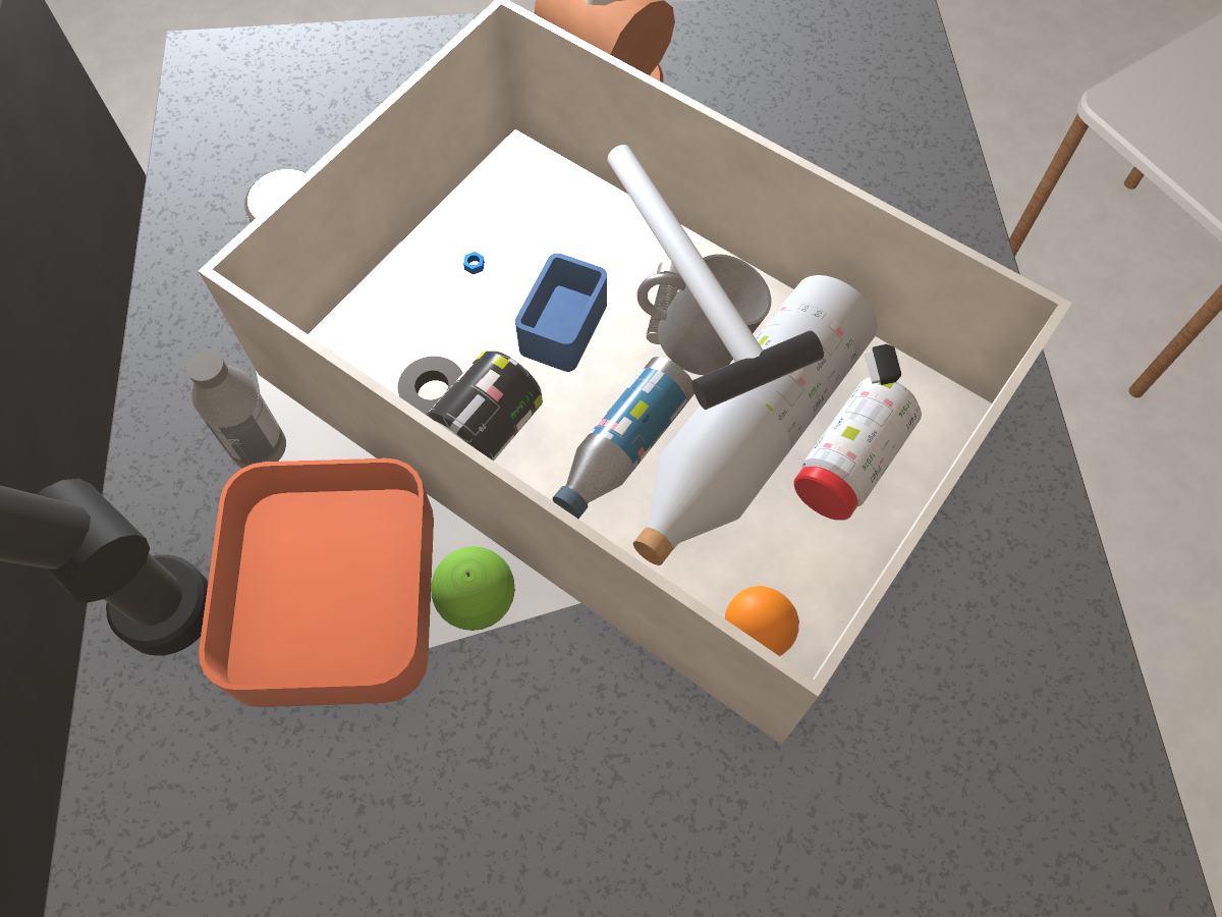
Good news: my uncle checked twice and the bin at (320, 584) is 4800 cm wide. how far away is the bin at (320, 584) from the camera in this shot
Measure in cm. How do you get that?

4800 cm can't be right, so I'll go by the picture.
Actual span: about 18.3 cm
Endpoints: (208, 582), (431, 582)
Apparent span = 431 - 208 = 223 px
Focal length: about 1060 px
Depth = focal length * actual span / apparent span = 1060 * 18.3 / 223 = 87.0 cm
